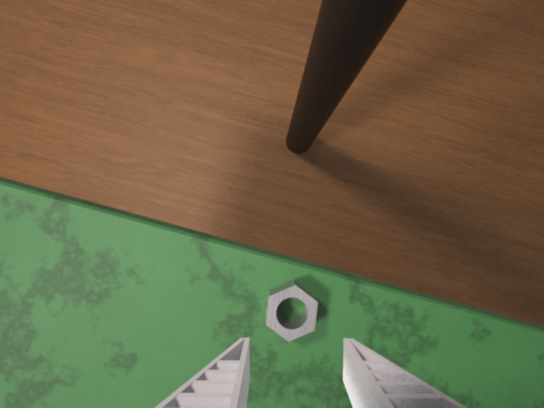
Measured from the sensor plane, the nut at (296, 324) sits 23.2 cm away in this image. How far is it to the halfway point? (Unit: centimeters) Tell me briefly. That comes to 11.6 cm.
